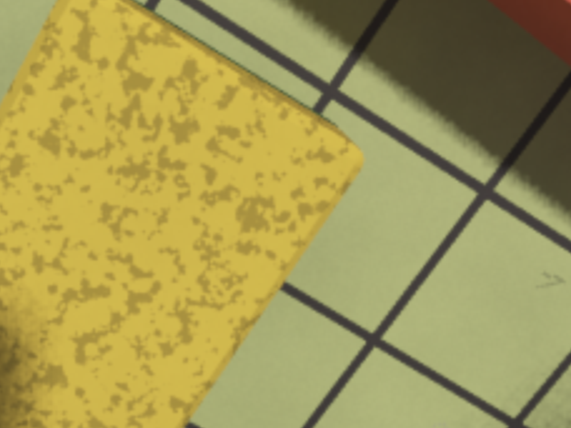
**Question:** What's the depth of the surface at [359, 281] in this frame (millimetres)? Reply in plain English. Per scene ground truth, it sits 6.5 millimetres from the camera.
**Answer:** I think there's been a mix-up: it looks like 194 millimetres, not 6.5 millimetres.

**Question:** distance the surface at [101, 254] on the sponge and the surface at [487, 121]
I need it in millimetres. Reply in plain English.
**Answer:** My estimate is 81 millimetres.

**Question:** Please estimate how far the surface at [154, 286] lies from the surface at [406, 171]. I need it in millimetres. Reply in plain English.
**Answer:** Around 59 millimetres, point to point.

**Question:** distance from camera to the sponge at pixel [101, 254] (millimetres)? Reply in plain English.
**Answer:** Around 156 millimetres.

